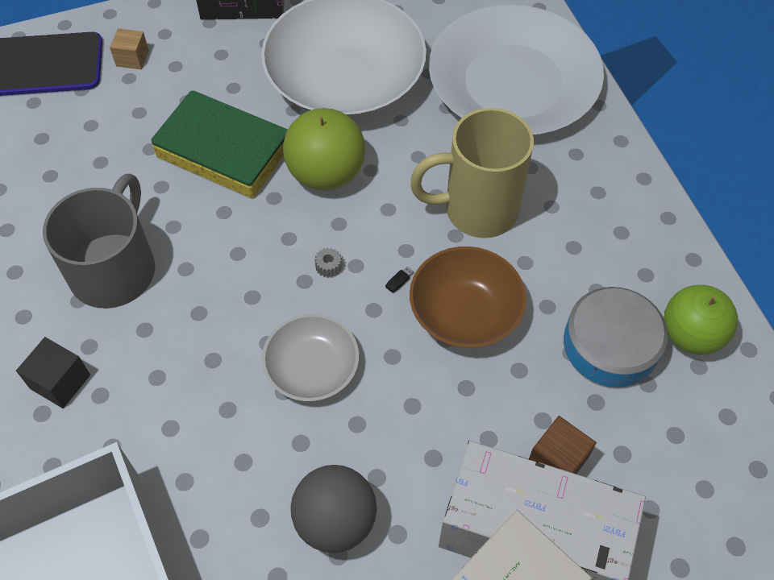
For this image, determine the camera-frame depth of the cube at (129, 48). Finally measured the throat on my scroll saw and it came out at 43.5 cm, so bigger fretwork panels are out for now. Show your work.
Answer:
Real span ≈ 4.0 cm
Edges: (110, 46), (148, 51)
Span in the image = sqrt((148 - 110)^2 + (51 - 46)^2) = 38 px
Focal length ≈ 960 px
Depth = focal length * real span / span in the image = 960 * 4.0 / 38 = 101.1 cm
